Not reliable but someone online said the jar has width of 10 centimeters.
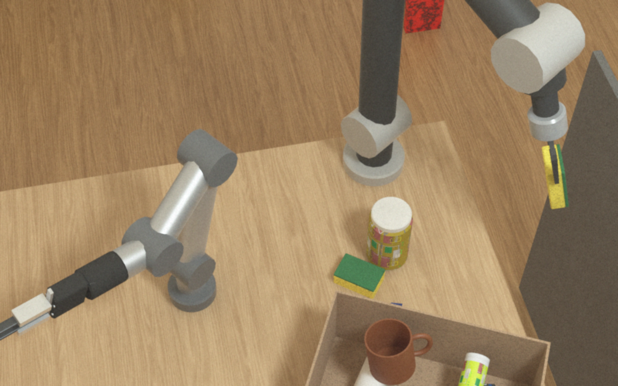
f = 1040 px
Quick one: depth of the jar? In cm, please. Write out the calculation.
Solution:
True size: about 8.5 cm
Edge pixels: (368, 231), (410, 235)
Apparent size = sqrt((410 - 368)^2 + (235 - 231)^2) = 42 px
Distance from the camera = focal length * true size / apparent size = 1040 * 8.5 / 42 = 210.5 cm
